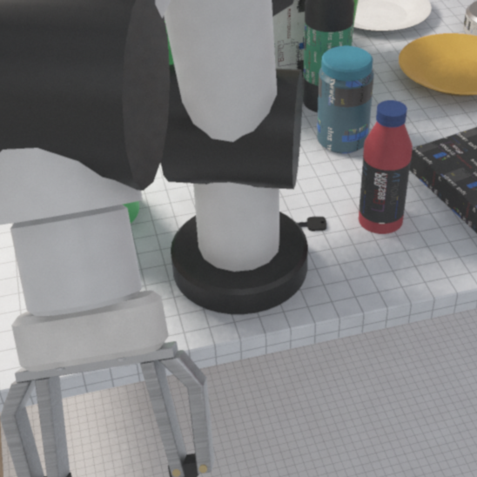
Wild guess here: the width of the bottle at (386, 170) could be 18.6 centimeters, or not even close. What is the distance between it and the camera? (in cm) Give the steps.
True size ≈ 4.8 cm
Edge pixels: (362, 165), (409, 169)
Size in the image = √((409 - 362)² + (169 - 165)²) = 47 px
Focal length ≈ 860 px
Distance = focal length · true size / size in the image = 860 · 4.8 / 47 = 87.8 cm
